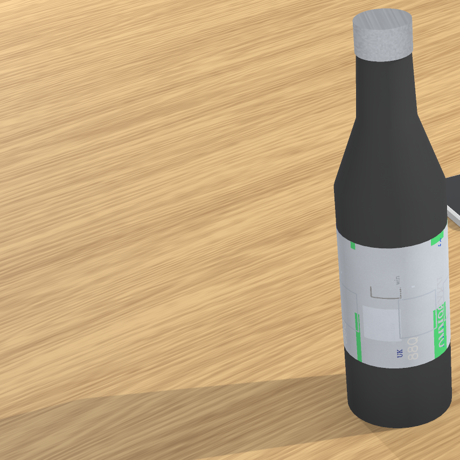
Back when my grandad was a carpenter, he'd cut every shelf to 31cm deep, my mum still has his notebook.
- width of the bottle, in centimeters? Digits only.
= 5.8
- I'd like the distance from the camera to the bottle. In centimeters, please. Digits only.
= 81.1
